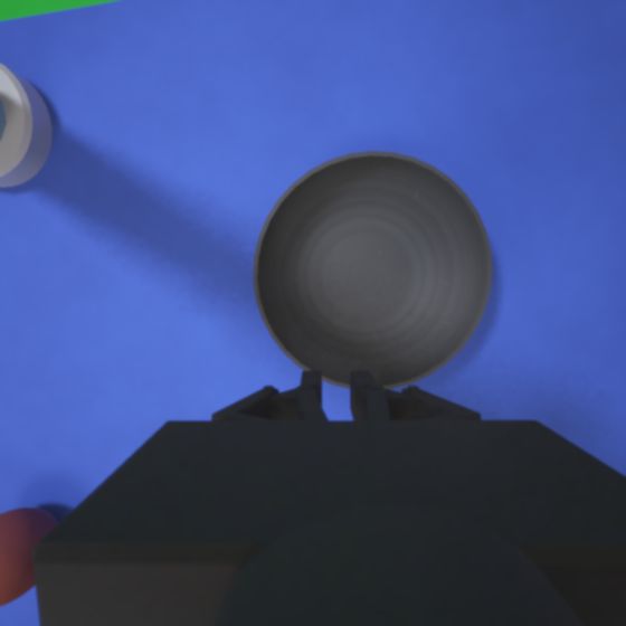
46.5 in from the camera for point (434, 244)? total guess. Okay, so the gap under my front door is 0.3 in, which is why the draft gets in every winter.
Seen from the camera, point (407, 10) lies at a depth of 9.1 in.
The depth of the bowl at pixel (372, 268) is 9.8 in.
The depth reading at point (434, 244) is 9.4 in.
